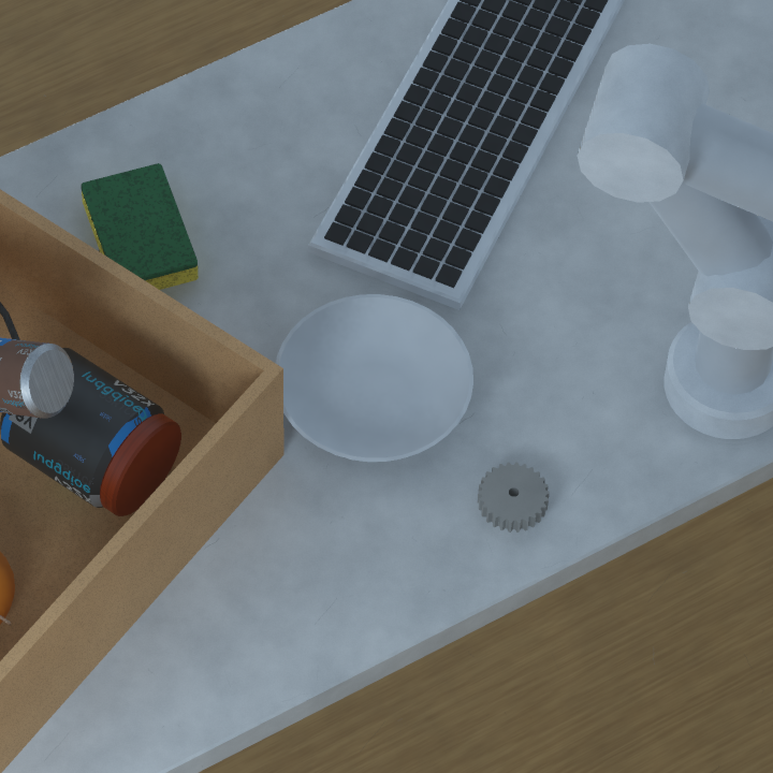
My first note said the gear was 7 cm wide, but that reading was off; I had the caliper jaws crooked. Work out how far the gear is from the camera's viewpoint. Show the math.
Physical size ≈ 5.2 cm
Edges: (478, 497), (548, 497)
Size in pixels = 548 − 478 = 70 px
Focal length ≈ 3210 px
Depth = focal length × physical size ÷ size in pixels = 3210 × 5.2 ÷ 70 = 238.5 cm
